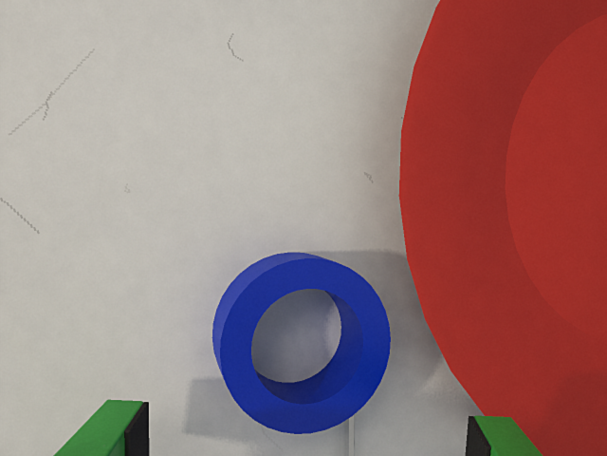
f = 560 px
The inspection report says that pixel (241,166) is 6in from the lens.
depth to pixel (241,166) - 6in
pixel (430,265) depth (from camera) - 6in
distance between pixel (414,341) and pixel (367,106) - 3in
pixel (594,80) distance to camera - 7in
